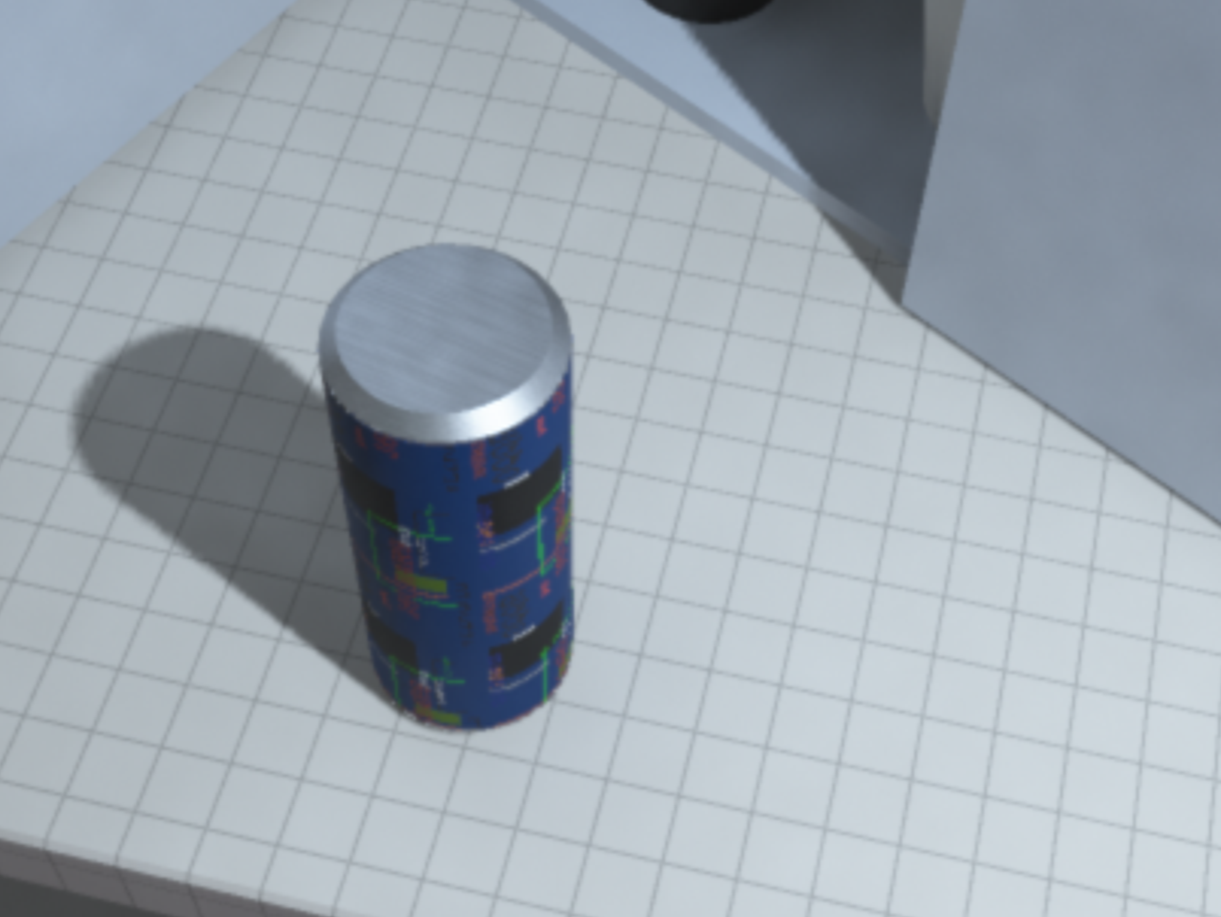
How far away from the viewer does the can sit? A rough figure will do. 41 centimetres
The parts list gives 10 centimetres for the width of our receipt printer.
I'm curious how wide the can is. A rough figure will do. 5 centimetres
